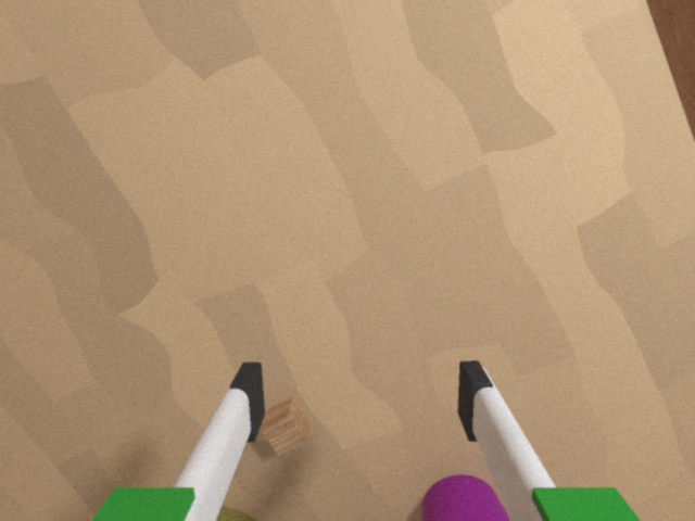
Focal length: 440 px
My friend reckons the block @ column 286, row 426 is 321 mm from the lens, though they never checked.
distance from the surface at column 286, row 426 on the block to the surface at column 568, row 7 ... 310 mm
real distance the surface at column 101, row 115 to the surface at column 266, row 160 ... 105 mm
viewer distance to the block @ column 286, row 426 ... 295 mm
